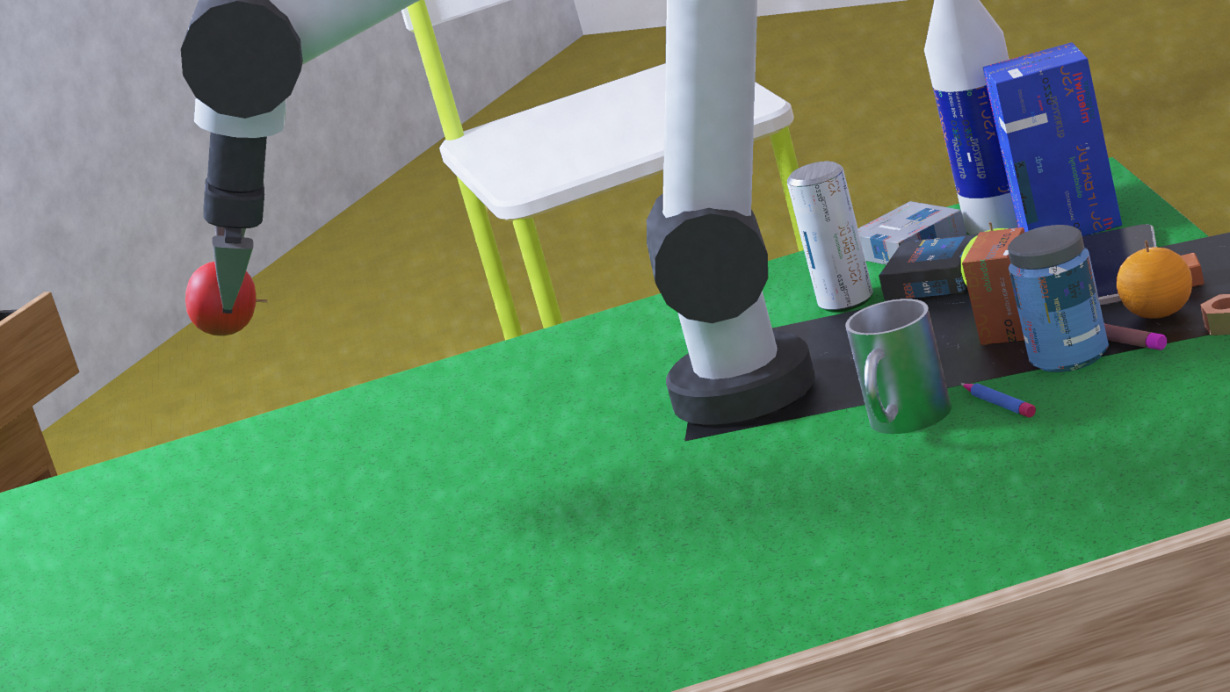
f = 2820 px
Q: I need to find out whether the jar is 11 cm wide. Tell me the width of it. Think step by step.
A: Distance from the camera ≈ 235.7 cm
Endpoints: (1017, 307), (1096, 290)
Size in the image = √((1096 - 1017)² + (307 - 290)²) = 81 px
True size = distance from the camera · size in the image / focal length = 235.7 · 81 / 2820 = 6.8 cm
